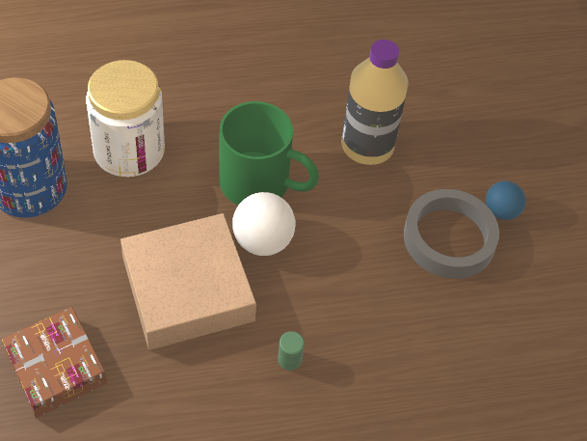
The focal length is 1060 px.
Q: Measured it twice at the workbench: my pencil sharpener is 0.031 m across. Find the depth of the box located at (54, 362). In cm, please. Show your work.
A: Actual span: about 7.5 cm
Opposite edges: (18, 378), (90, 343)
Apparent span = sqrt((90 - 18)^2 + (378 - 343)^2) = 80 px
Depth = focal length * actual span / apparent span = 1060 * 7.5 / 80 = 99.4 cm
